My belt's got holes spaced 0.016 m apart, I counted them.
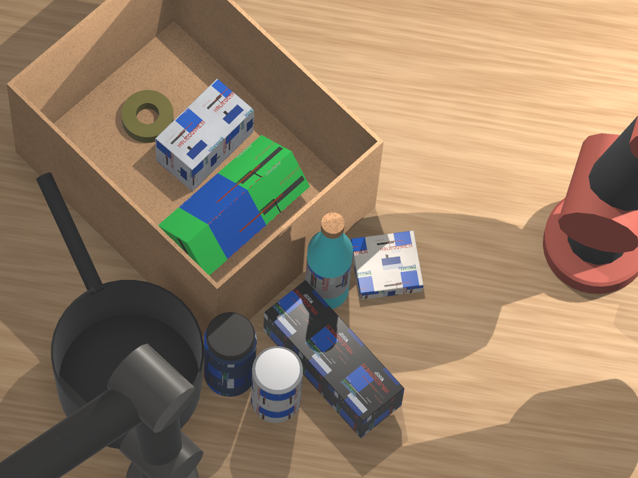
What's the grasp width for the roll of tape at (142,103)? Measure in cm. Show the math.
Distance from the camera: about 442.0 cm
Endpoints: (127, 98), (163, 130)
Span in the image = sqrt((163 - 127)^2 + (130 - 98)^2) = 48 px
Focal length: about 3210 px
Actual span = distance from the camera * span in the image / focal length = 442.0 * 48 / 3210 = 6.6 cm
